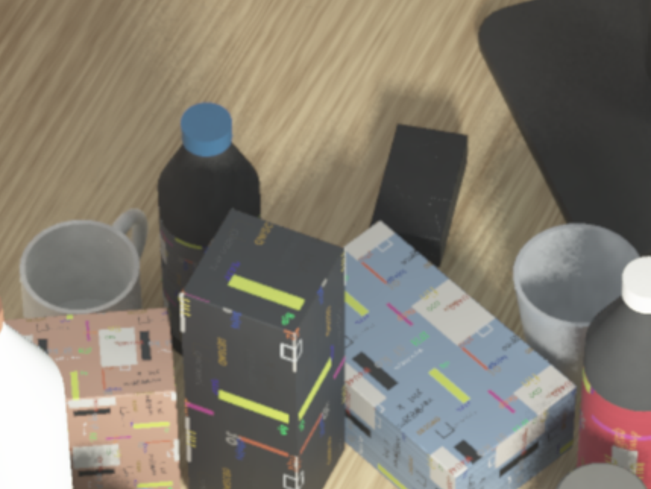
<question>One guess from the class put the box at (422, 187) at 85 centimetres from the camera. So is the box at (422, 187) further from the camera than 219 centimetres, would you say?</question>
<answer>Yes.</answer>
